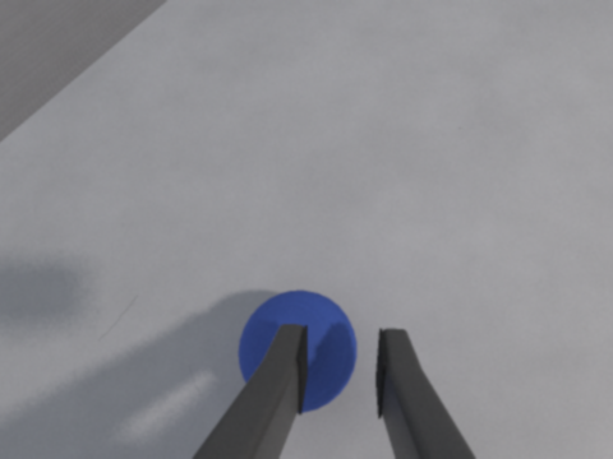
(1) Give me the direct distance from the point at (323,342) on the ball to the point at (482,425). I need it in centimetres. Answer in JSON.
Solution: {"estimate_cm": 7.1}
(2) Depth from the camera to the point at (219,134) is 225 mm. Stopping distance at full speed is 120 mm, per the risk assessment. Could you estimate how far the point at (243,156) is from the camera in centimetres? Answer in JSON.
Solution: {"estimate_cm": 21.5}
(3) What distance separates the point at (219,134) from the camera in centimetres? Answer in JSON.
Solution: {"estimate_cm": 22.5}
